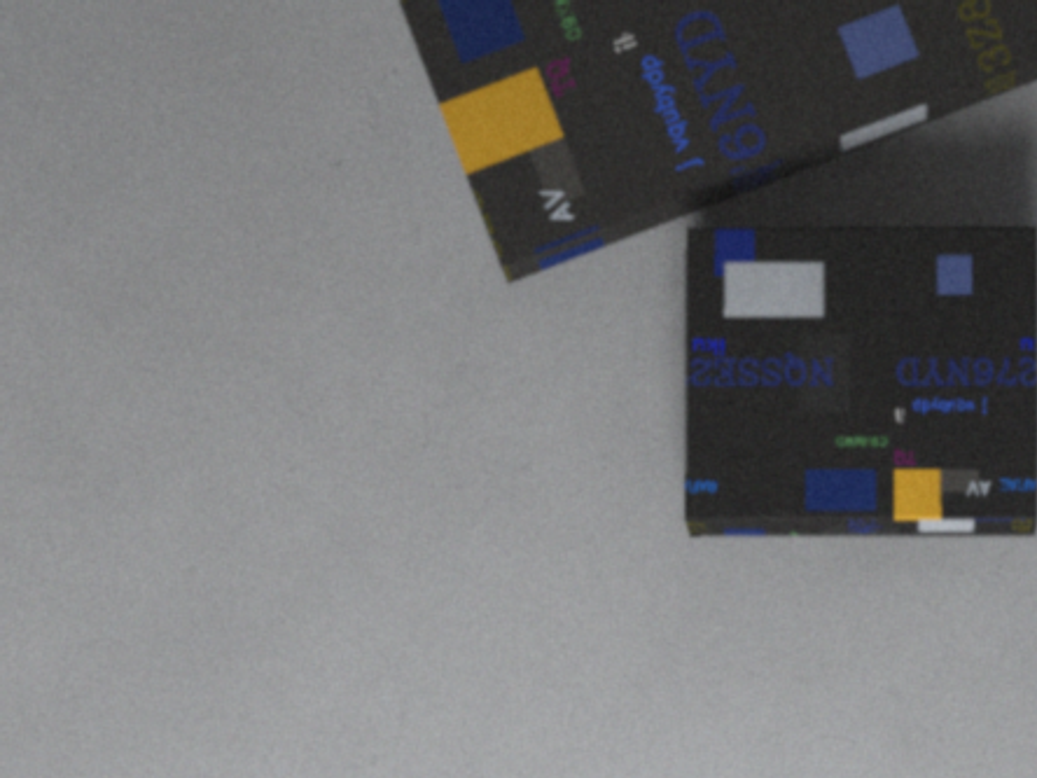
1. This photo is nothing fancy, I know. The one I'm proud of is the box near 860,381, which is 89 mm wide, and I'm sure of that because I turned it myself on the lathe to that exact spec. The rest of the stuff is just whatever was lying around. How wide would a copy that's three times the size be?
That comes to 267 mm.
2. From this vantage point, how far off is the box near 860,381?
It's 1176 mm away.
